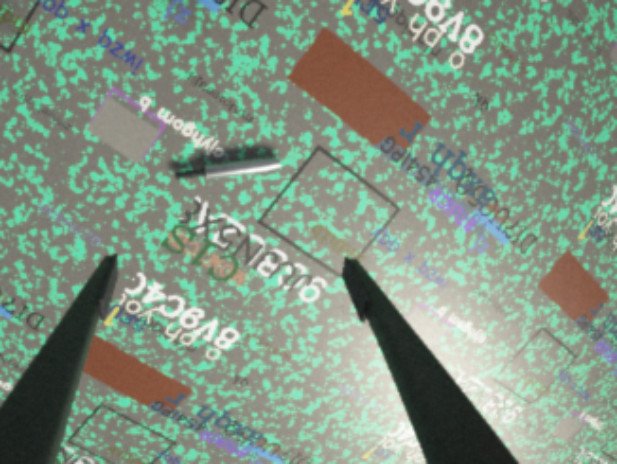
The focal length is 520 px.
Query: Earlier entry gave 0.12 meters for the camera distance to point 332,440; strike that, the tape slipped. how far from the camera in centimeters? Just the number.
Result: 31.8
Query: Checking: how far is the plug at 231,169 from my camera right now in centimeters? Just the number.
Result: 22.5
